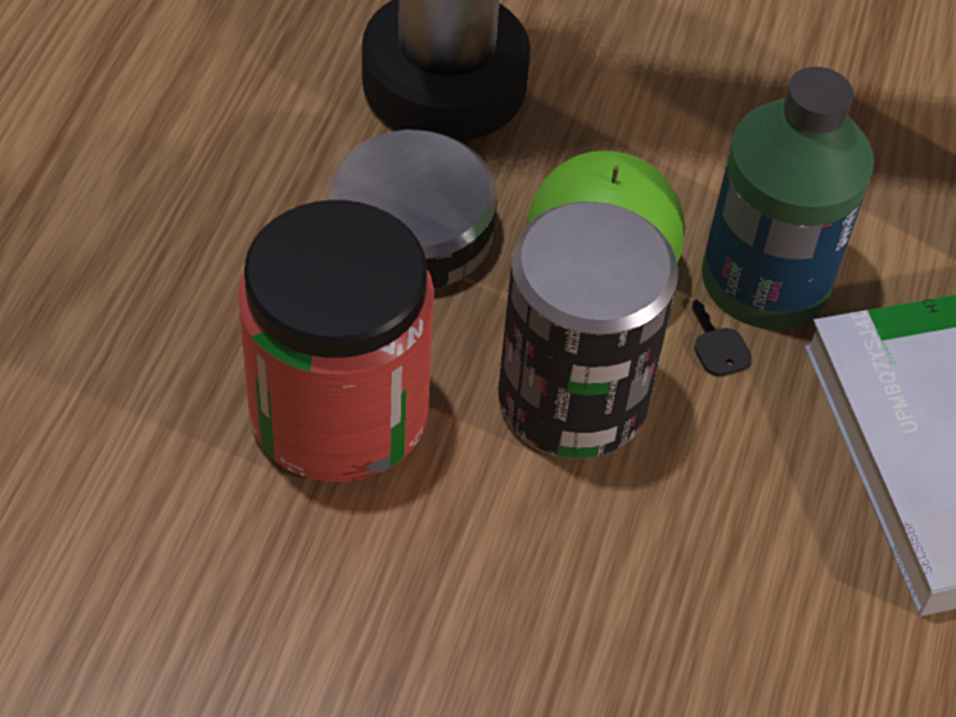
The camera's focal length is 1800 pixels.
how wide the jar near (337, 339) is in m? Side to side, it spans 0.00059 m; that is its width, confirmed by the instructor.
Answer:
0.00059 m can't be right. It looks like about 0.081 m.
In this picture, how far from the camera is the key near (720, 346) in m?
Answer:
0.904 m
